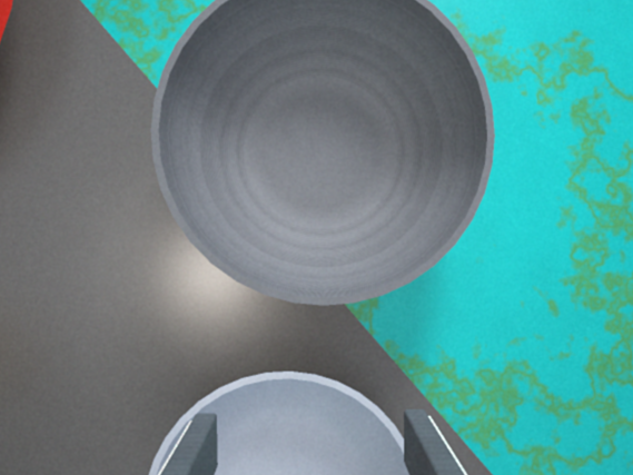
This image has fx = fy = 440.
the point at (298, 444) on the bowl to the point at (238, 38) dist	7.3 in
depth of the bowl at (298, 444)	8.2 in
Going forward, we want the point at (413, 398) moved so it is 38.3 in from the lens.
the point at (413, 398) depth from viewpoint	8.4 in
